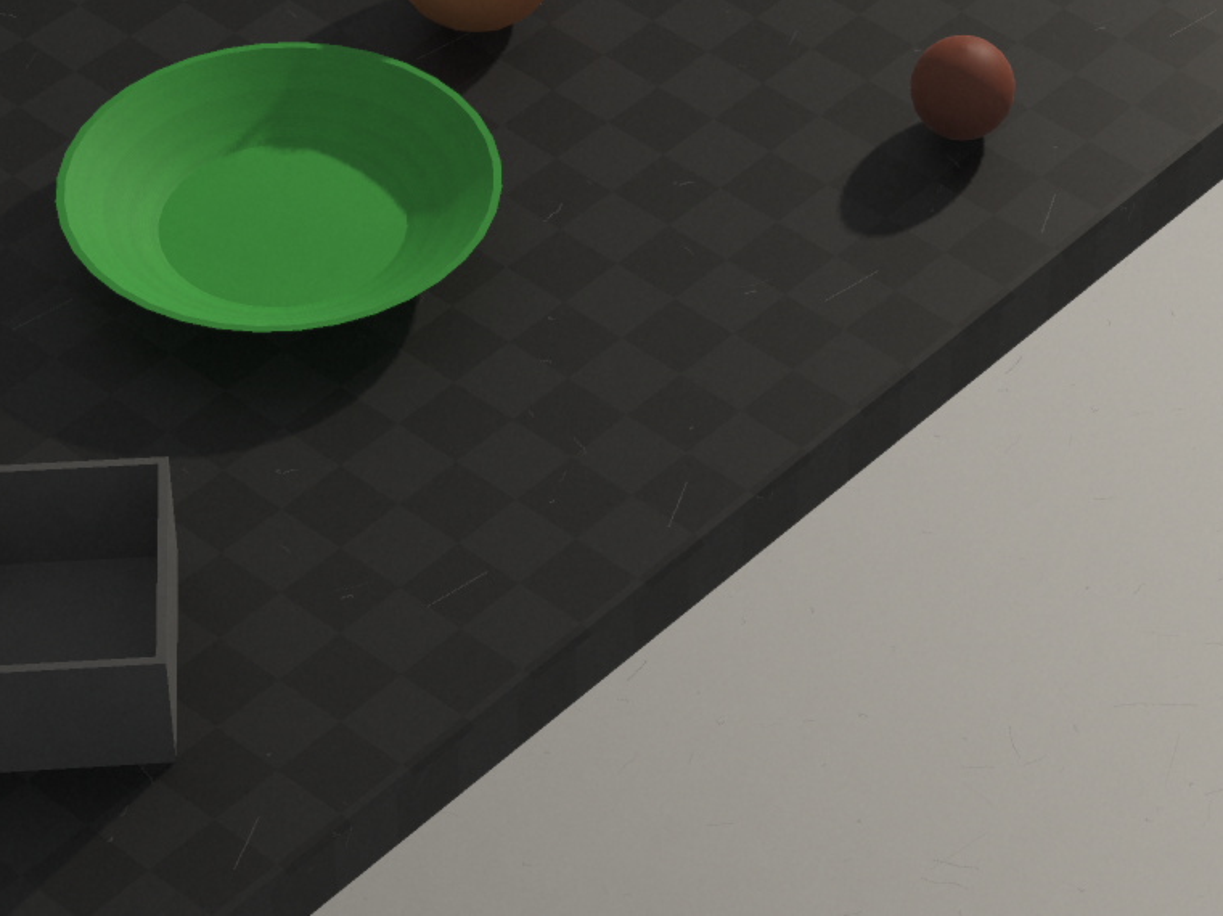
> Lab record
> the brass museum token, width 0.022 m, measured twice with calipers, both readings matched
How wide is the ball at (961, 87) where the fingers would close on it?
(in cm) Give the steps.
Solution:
Distance from the camera ≈ 176.7 cm
Endpoints: (910, 87), (1013, 87)
Span in pixels = 1013 - 910 = 103 px
Focal length ≈ 4700 px
Actual span = distance from the camera × span in pixels / focal length = 176.7 × 103 / 4700 = 3.9 cm
